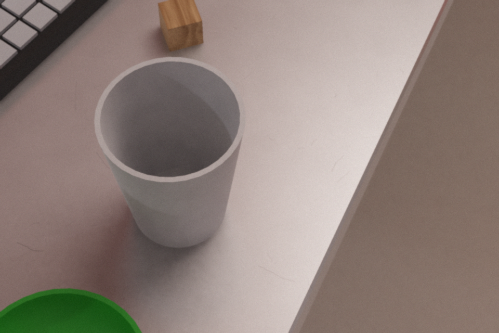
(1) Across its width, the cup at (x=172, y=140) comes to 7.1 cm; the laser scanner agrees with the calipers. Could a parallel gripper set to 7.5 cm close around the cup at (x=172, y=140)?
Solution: yes
